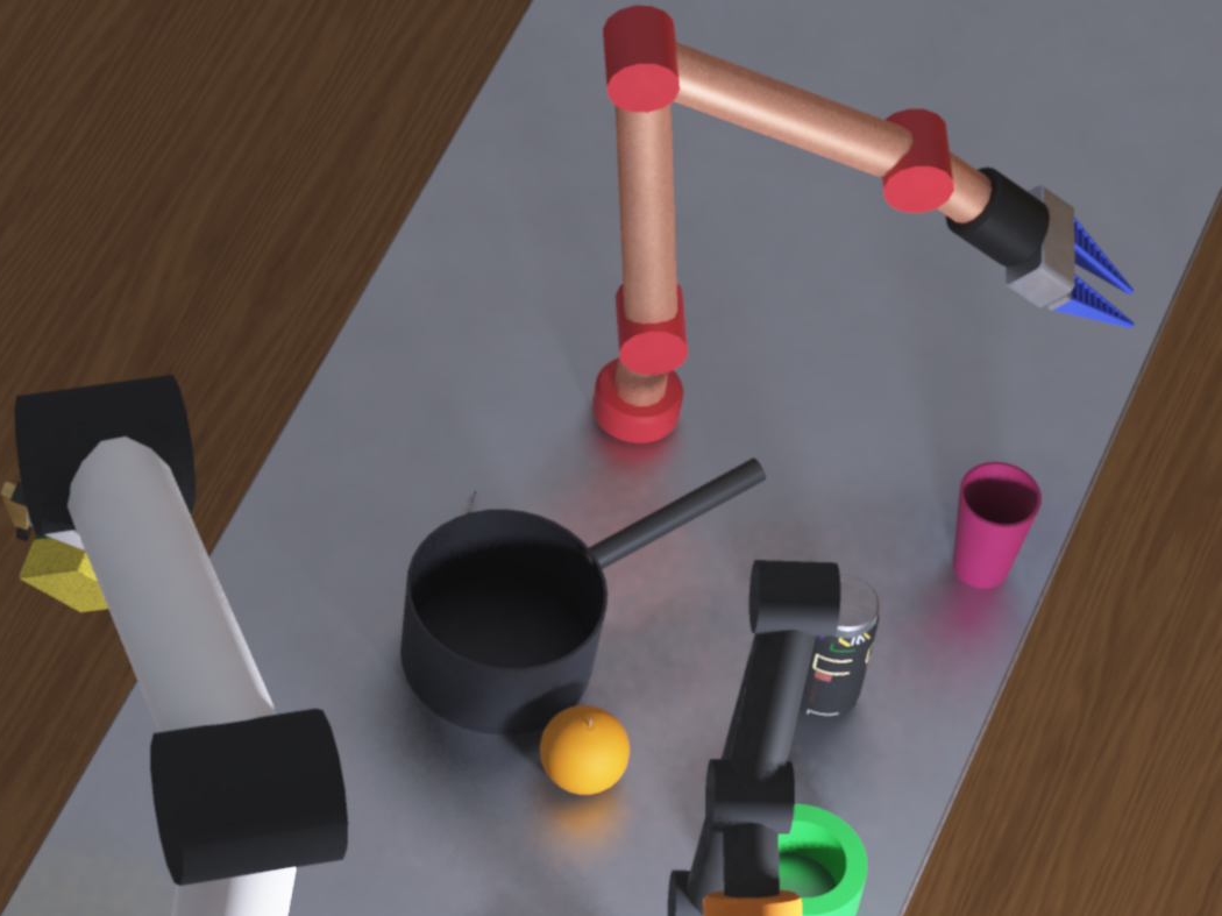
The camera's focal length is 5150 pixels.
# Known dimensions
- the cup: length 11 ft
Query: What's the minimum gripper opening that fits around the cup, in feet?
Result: 0.2 ft
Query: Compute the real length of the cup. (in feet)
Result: I think there's been a mix-up: it looks like 0.4 ft, not 11 ft.
